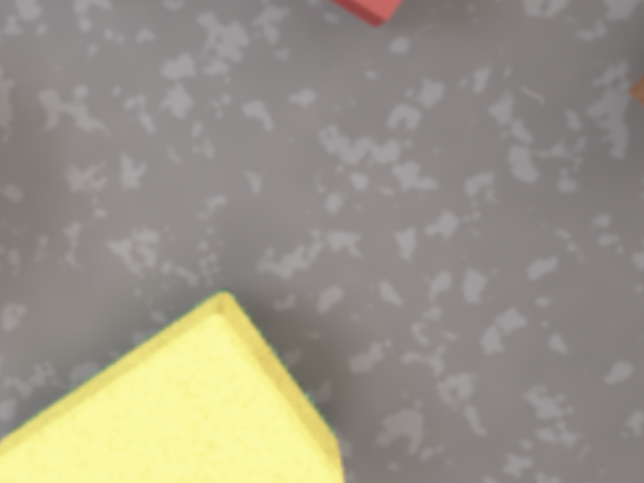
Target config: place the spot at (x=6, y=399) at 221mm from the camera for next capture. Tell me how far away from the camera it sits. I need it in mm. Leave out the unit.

290

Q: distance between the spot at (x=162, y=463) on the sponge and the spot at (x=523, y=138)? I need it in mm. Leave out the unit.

149

